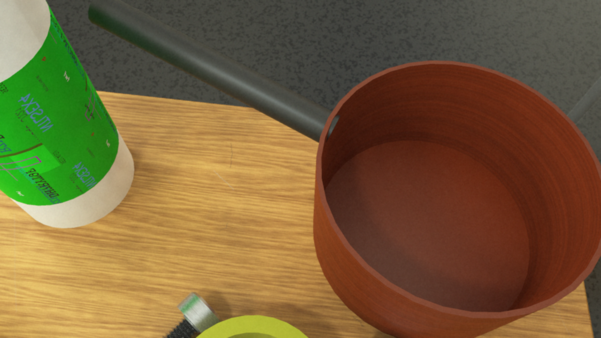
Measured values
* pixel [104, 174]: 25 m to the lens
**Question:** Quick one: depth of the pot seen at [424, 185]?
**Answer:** 0.377 m

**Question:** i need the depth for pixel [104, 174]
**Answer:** That 25 m doesn't fit this picture. I'd estimate 0.333 m.

